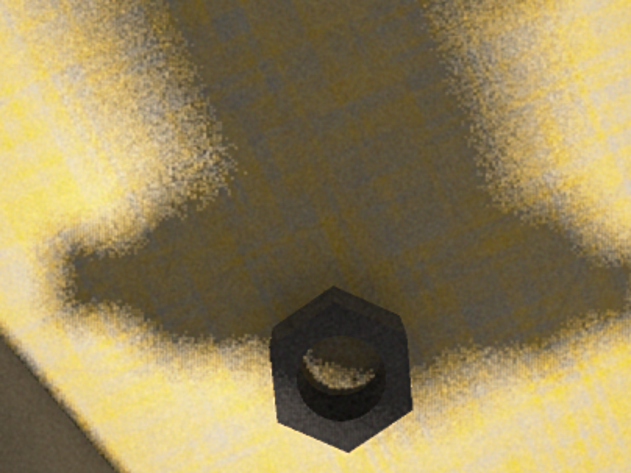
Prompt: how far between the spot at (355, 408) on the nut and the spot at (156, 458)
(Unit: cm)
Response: 5.5 cm.

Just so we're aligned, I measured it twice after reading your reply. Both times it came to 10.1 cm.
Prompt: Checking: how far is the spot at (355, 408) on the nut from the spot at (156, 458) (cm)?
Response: 10.1 cm.

